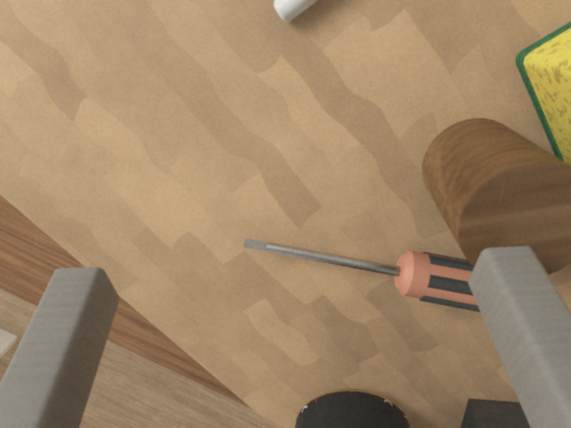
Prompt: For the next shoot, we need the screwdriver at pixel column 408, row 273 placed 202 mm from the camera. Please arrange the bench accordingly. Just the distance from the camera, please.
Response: about 169 mm

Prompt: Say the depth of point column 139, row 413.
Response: about 1462 mm

